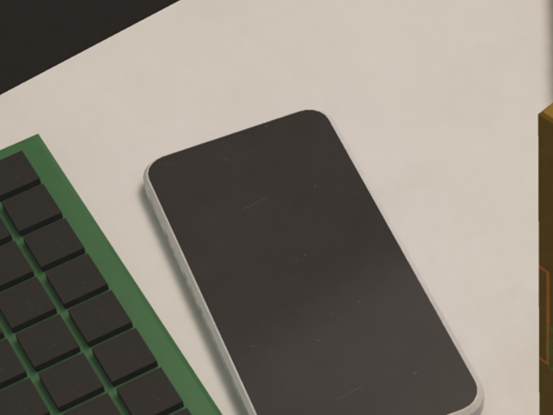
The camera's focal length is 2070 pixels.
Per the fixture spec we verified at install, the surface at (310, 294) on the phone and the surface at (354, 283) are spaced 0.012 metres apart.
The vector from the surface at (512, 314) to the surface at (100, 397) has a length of 0.11 metres.
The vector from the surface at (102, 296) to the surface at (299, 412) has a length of 0.063 metres.
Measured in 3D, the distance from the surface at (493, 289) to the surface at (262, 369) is 0.067 metres.
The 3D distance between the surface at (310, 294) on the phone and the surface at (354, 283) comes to 0.012 metres.
